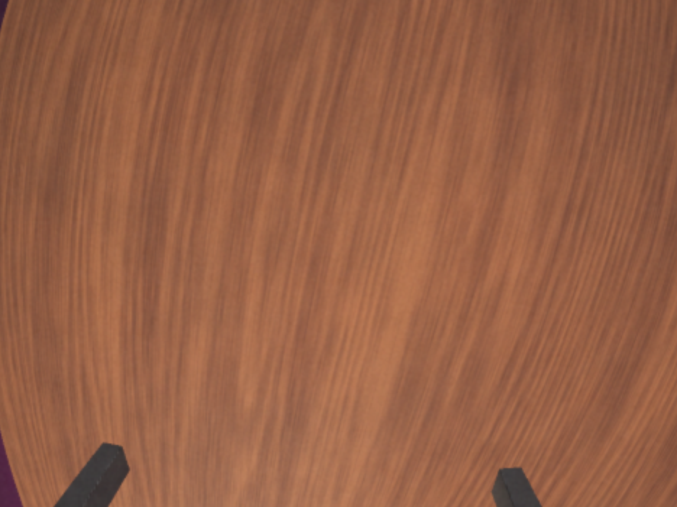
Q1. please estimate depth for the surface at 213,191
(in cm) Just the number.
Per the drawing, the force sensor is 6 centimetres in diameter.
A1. 13.5

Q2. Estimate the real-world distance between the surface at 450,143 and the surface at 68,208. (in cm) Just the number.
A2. 14.2

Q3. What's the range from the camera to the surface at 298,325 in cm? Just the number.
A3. 14.1

